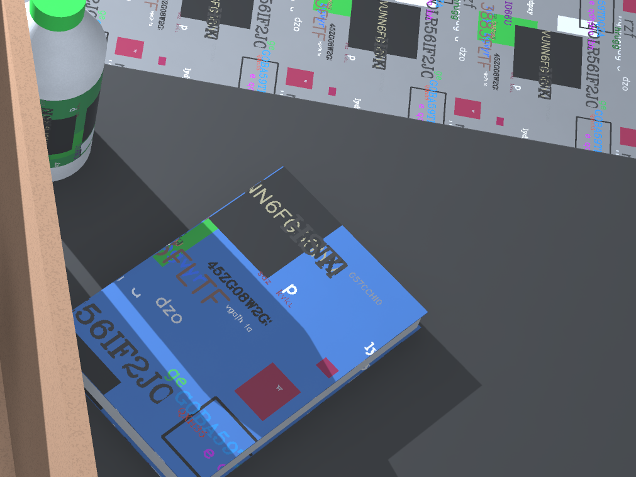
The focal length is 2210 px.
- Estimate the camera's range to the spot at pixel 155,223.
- 128.7 centimetres or so.
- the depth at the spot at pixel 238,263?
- The spot at pixel 238,263 sits about 126 centimetres away.
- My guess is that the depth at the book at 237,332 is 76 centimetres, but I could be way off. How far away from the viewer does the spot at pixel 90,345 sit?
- Close to 121.6 centimetres.
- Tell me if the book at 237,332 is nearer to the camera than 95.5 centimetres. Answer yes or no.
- no
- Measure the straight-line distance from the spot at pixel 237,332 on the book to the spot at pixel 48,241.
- Close to 24.3 centimetres.
